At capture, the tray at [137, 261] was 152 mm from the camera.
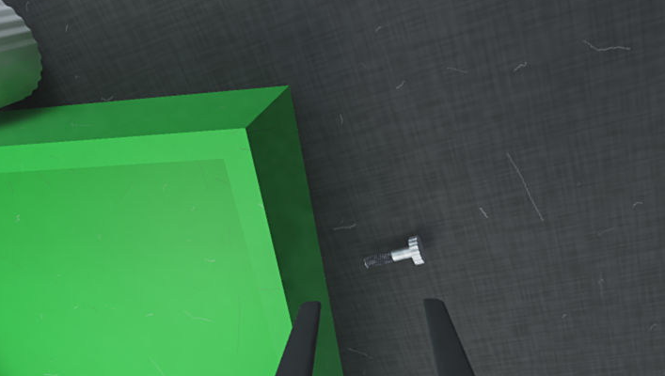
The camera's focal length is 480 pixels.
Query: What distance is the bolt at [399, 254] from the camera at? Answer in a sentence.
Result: The camera is separated from the bolt at [399, 254] by 130 mm.
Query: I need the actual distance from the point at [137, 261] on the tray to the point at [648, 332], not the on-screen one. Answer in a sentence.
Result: Measured point to point, the point at [137, 261] on the tray and the point at [648, 332] are 152 mm apart.
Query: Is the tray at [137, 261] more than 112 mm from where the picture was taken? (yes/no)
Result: Yes.
